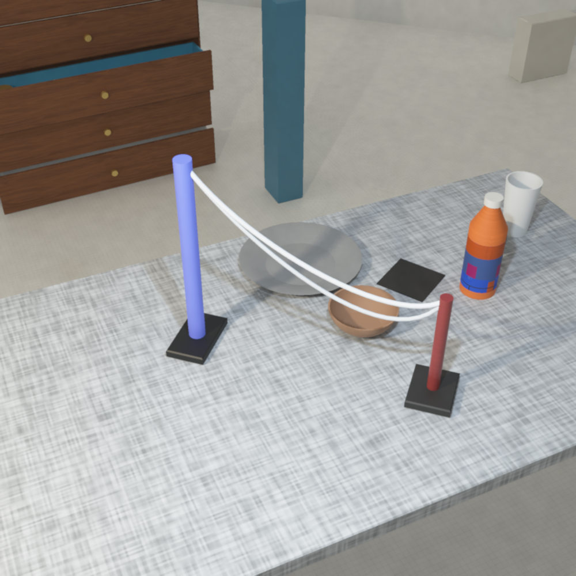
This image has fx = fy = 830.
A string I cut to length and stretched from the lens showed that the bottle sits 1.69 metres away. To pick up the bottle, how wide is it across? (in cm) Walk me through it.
Depth: about 169.0 cm (as stated)
Endpoints: (466, 242), (503, 249)
Size in the image = sqrt((503 - 466)^2 + (249 - 242)^2) = 38 px
Real size = depth * size in the image / focal length = 169.0 * 38 / 830 = 7.7 cm
